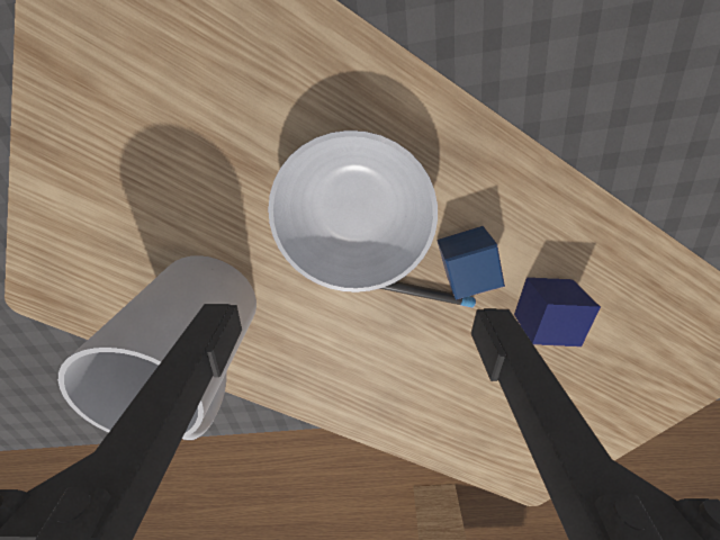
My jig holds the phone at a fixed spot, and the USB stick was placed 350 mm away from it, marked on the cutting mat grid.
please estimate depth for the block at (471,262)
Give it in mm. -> 222
